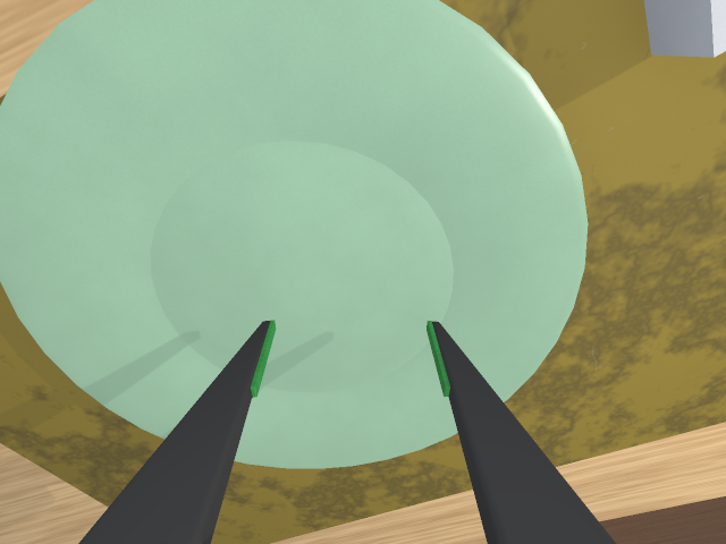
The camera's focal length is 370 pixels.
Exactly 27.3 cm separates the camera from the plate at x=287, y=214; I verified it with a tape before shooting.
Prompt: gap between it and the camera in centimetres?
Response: 27.3 cm

